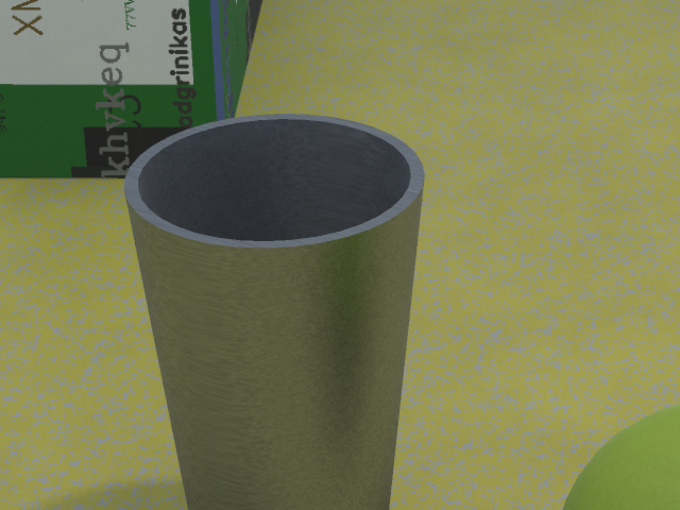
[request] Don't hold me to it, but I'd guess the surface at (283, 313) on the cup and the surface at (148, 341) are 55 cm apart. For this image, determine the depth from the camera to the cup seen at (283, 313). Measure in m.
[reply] 0.508 m
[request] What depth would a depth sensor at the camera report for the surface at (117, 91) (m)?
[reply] 0.724 m
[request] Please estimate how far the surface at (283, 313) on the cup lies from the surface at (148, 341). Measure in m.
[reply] 0.149 m
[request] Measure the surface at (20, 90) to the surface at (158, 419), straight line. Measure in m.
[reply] 0.152 m
